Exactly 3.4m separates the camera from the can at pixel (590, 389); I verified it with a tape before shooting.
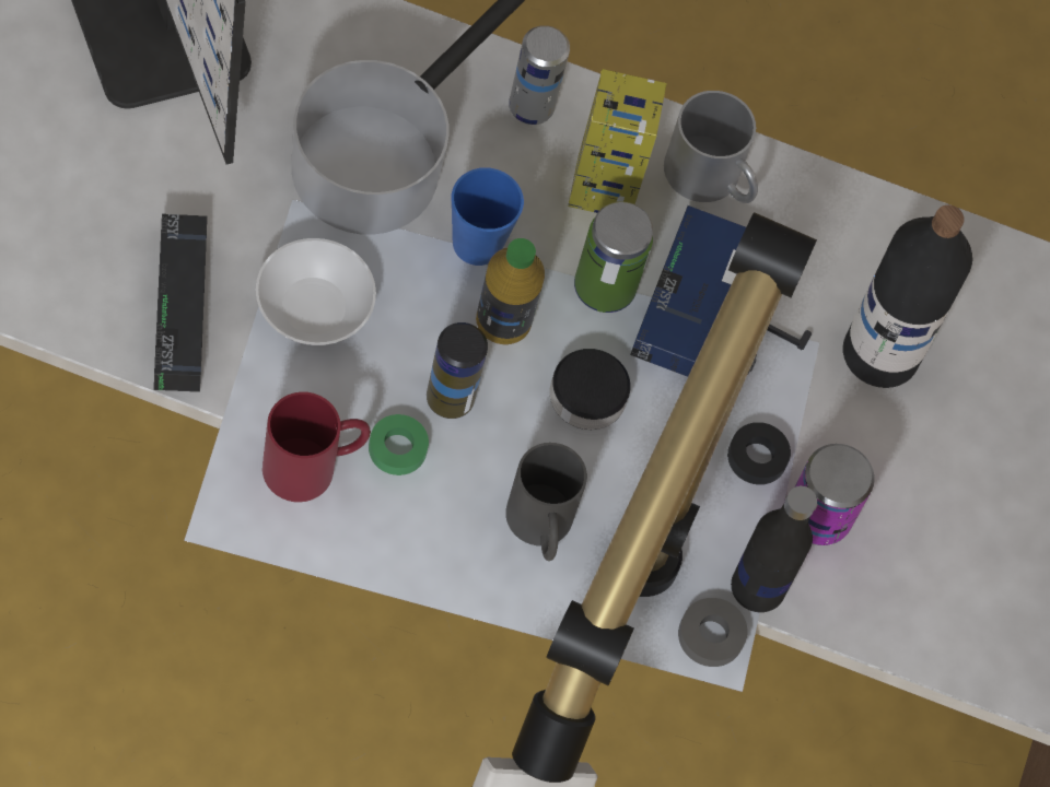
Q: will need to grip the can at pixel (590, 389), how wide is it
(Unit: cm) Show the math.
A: Depth ≈ 340.0 cm (from the question)
Opposite edges: (552, 376), (626, 401)
Size in pixels = sqrt((626 - 552)^2 + (401 - 376)^2) = 78 px
Focal length ≈ 3110 px
Physical size = depth * size in pixels / focal length = 340.0 * 78 / 3110 = 8.5 cm
